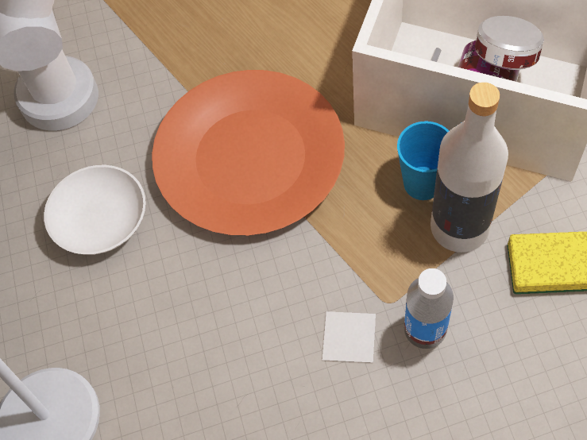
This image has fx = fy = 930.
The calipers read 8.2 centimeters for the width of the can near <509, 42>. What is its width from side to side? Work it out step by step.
True size = 8.2 cm (your figure)
No estimate is needed, so the answer is 8.2 cm.
